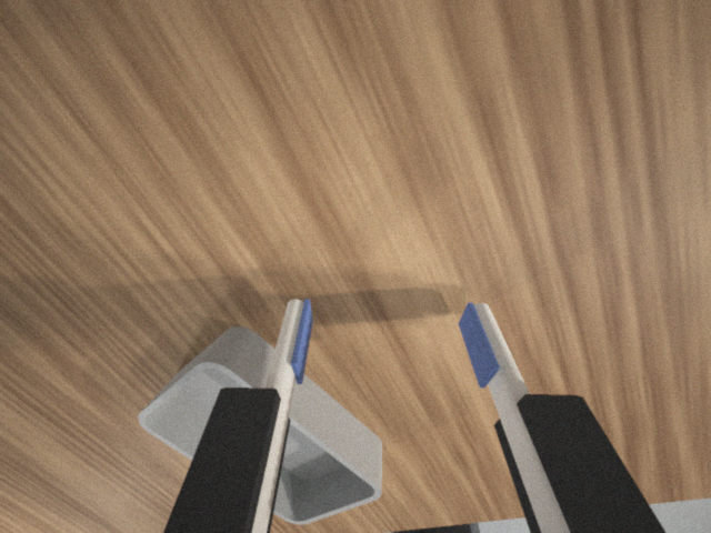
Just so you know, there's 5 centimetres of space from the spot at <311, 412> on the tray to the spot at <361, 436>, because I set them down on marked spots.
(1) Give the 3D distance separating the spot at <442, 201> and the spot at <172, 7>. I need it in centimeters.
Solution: 14 centimetres
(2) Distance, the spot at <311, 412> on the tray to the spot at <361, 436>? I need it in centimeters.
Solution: 5 centimetres
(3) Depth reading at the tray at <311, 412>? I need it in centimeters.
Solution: 17 centimetres from the camera.
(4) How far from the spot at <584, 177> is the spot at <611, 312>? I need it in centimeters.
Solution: It comes to 8 centimetres.
